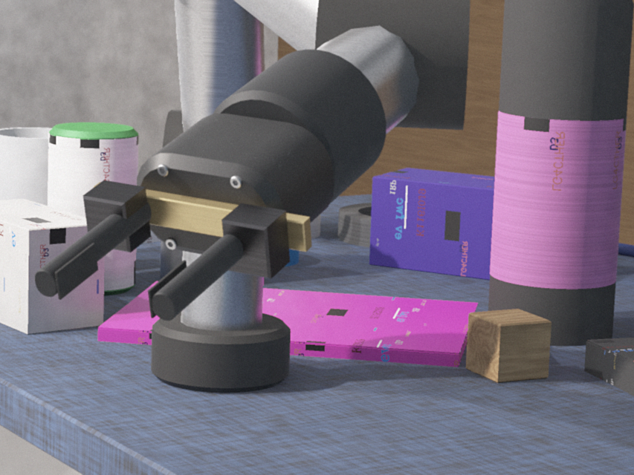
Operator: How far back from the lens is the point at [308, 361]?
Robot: 1241 mm
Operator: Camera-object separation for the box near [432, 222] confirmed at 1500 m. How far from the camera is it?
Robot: Roughly 1547 mm. The 1500 m figure must have the wrong number or unit.
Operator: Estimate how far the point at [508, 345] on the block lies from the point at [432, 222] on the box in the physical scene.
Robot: 357 mm
